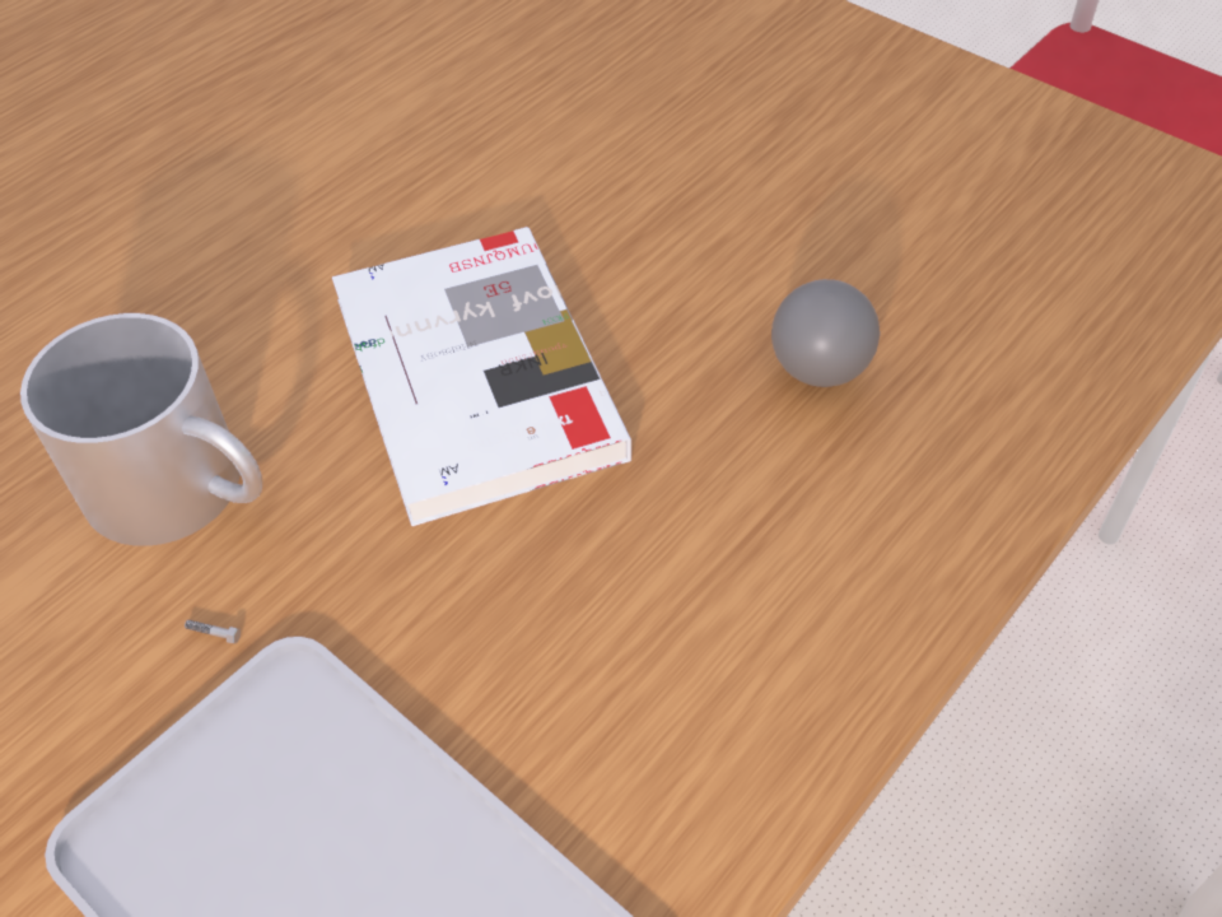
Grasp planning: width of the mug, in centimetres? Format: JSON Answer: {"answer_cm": 8.5}
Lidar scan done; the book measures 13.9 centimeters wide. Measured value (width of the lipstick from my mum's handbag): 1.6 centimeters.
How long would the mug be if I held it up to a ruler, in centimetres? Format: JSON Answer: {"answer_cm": 13.5}
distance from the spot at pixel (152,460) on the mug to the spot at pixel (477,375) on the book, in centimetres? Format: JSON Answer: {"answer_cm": 20.3}
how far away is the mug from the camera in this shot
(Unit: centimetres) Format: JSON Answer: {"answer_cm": 70.8}
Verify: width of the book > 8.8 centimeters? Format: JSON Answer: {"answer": true}
